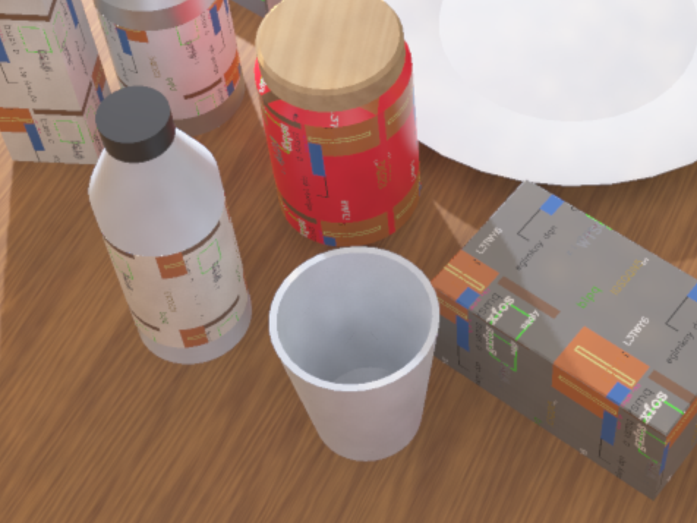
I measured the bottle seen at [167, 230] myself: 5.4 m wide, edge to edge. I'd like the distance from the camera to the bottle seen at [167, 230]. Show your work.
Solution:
5.4 m can't be right, so I'll go by the picture.
Actual size ≈ 5.4 cm
Edges: (105, 244), (226, 204)
Size in pixels = √((226 − 105)² + (244 − 204)²) = 127 px
Focal length ≈ 1470 px
Depth = focal length × actual size ÷ size in pixels = 1470 × 5.4 ÷ 127 = 62.5 cm
